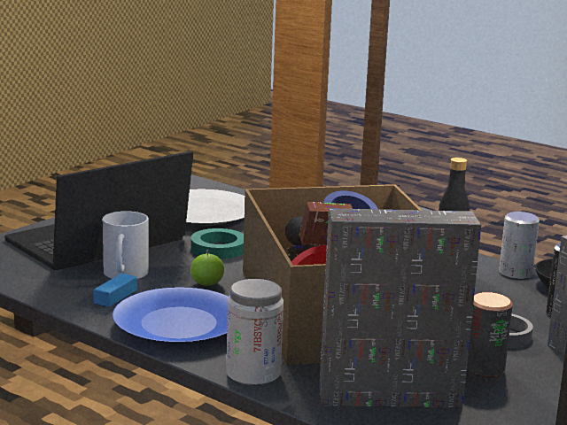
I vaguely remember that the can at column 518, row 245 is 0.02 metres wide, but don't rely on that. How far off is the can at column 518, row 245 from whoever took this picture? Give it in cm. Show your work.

Real size ≈ 6.3 cm
Edge pixels: (502, 243), (535, 247)
Size in pixels = √((535 - 502)² + (247 - 243)²) = 33 px
Focal length ≈ 1060 px
Depth = focal length · real size / size in pixels = 1060 · 6.3 / 33 = 202.4 cm
